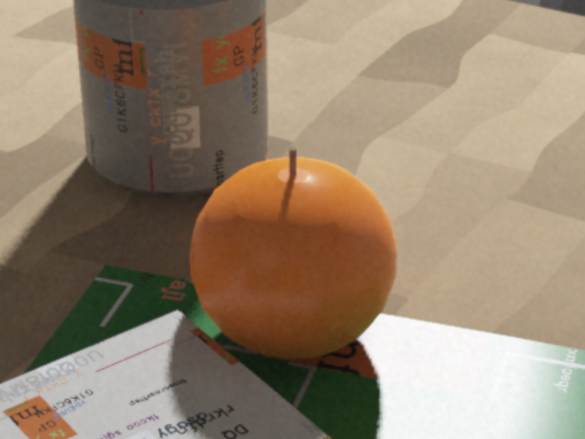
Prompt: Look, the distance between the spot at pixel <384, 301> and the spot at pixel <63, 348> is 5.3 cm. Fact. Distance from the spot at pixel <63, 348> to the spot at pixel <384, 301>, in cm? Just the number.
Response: 5.3

